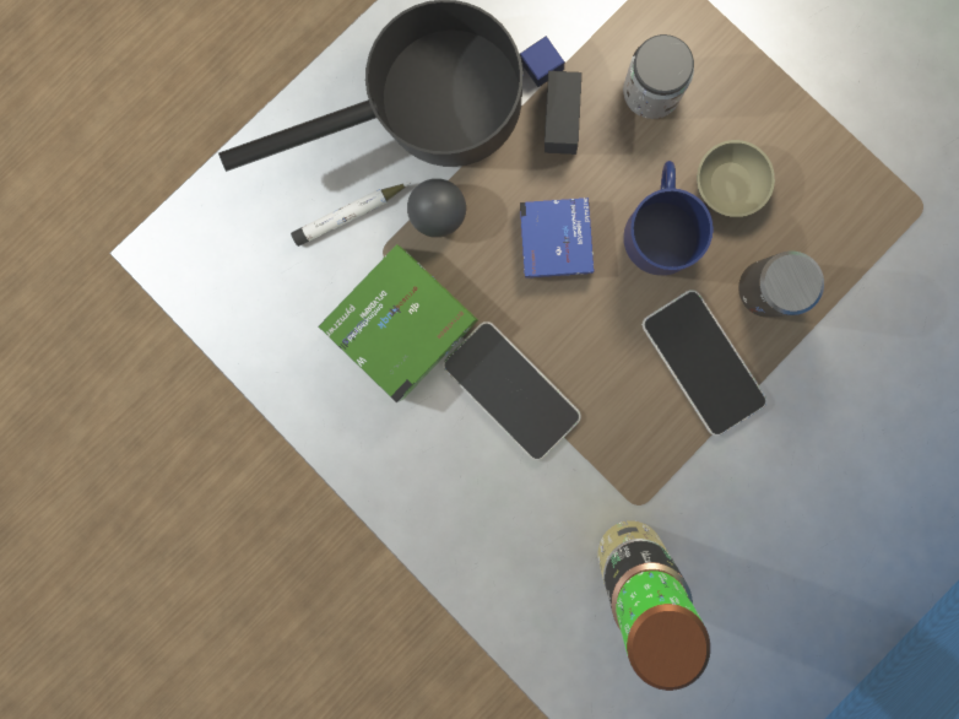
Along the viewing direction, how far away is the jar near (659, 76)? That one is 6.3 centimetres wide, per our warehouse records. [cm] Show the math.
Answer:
Real span ≈ 6.3 cm (from the question)
Opposite edges: (629, 66), (688, 86)
Apparent span = sqrt((688 - 629)^2 + (86 - 66)^2) = 62 px
Focal length ≈ 1000 px
Distance = focal length * real span / apparent span = 1000 * 6.3 / 62 = 101.6 cm
